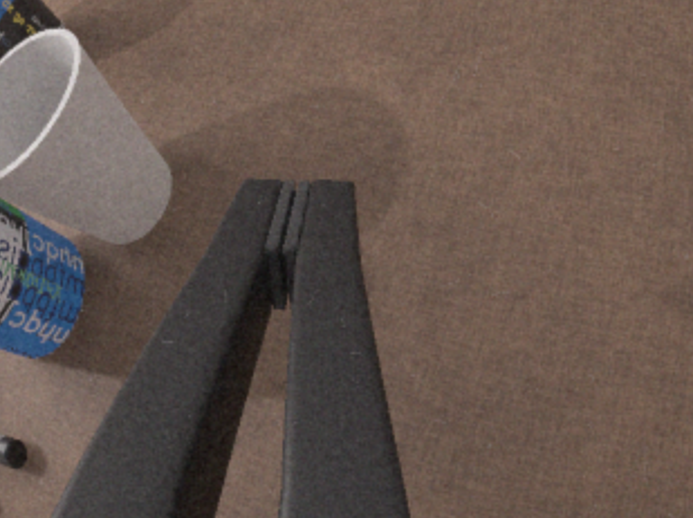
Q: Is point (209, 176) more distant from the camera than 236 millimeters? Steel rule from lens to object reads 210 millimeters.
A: no
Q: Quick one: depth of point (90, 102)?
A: 153 millimeters
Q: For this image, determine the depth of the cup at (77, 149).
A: 153 millimeters
